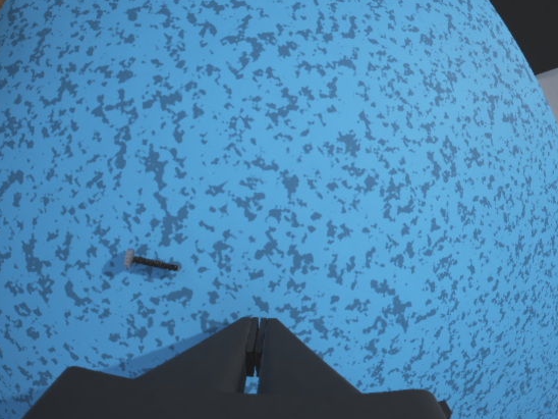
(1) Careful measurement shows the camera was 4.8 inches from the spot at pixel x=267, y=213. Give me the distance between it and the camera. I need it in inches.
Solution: 4.8 inches
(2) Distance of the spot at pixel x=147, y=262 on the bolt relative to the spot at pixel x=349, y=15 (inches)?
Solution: 5.3 inches
